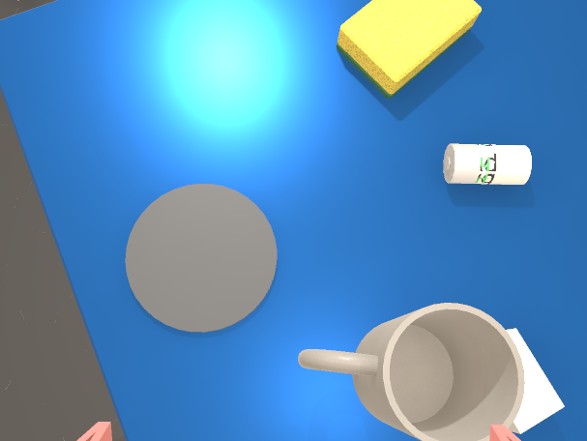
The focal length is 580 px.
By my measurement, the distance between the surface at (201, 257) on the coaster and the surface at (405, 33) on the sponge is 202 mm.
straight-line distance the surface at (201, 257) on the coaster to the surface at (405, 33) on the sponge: 202 mm
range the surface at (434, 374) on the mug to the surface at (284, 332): 96 mm
